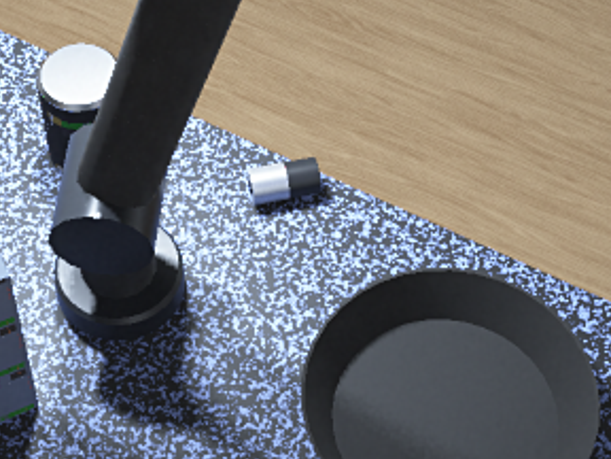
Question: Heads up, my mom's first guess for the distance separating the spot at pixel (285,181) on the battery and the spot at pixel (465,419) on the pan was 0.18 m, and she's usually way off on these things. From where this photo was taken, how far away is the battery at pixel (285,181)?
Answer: Roughly 1.52 m

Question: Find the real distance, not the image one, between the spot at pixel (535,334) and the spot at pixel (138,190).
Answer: Roughly 0.37 m

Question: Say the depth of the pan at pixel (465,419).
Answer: Roughly 1.43 m

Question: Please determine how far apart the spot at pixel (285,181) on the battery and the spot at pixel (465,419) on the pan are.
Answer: Roughly 0.26 m

